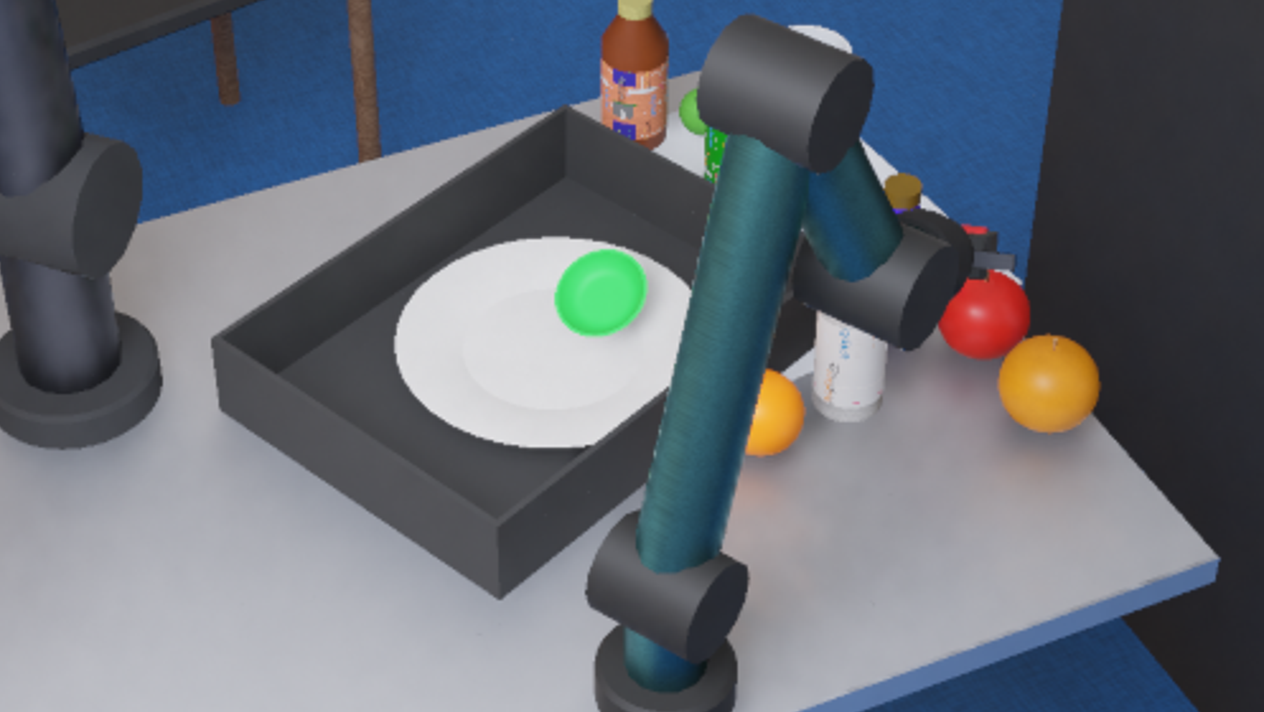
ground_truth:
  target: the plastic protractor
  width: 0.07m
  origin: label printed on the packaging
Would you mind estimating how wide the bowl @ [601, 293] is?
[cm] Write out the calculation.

Distance ≈ 209.0 cm
Edge pixels: (567, 326), (634, 259)
Span in the image = √((634 - 567)² + (326 - 259)²) = 95 px
Focal length ≈ 2600 px
Real span = distance · span in the image / focal length = 209.0 · 95 / 2600 = 7.6 cm
